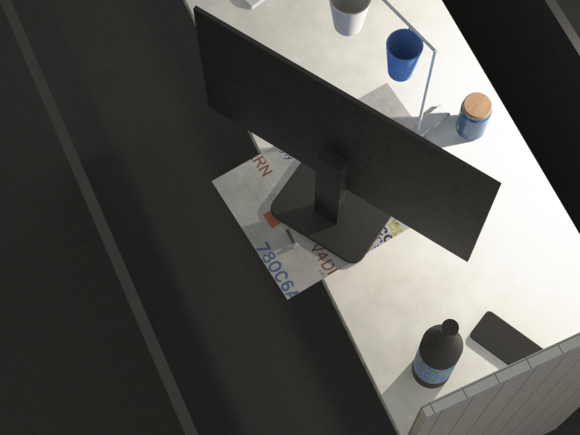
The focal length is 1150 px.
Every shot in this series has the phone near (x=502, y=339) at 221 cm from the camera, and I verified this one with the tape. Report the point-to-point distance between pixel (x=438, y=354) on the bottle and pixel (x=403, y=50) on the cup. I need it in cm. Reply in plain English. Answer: A string stretched from pixel (x=438, y=354) on the bottle to pixel (x=403, y=50) on the cup would measure 57 cm.
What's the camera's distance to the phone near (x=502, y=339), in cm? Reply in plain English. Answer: The phone near (x=502, y=339) has a depth from the camera of 221 cm.
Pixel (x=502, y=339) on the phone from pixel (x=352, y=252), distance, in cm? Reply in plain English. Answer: The 3D distance between pixel (x=502, y=339) on the phone and pixel (x=352, y=252) comes to 33 cm.
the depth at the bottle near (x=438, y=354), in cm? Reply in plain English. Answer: The distance between the lens and the bottle near (x=438, y=354) is 200 cm.
